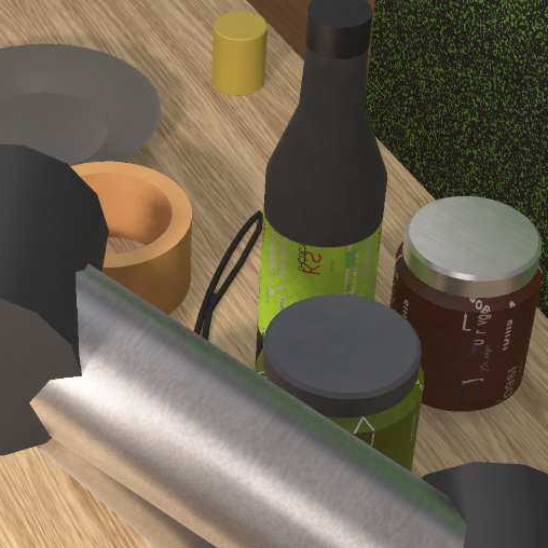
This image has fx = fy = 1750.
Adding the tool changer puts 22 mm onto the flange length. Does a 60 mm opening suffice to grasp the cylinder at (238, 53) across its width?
Yep
